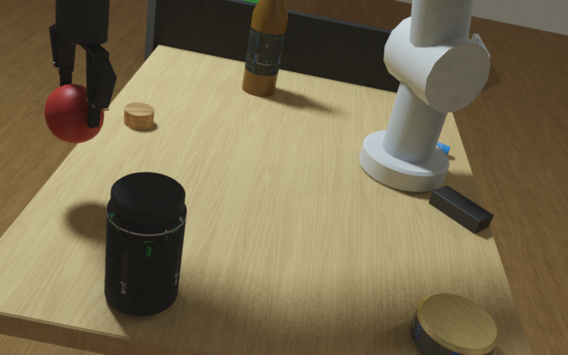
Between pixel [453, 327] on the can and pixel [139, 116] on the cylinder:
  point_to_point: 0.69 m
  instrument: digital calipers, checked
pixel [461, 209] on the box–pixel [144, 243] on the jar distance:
0.6 m.
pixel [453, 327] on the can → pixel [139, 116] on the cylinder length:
0.69 m.
